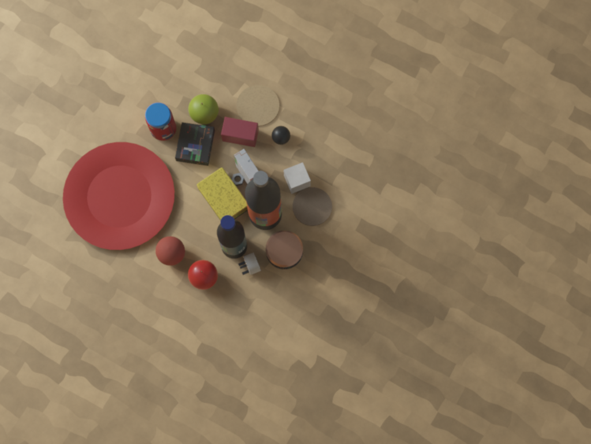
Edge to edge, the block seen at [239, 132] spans 0.05 m.
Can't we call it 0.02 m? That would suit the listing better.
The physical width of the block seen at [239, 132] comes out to 0.05 m.
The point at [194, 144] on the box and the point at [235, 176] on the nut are 0.12 m apart.
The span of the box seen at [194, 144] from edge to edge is 0.08 m.
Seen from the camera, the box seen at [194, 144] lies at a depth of 2.48 m.
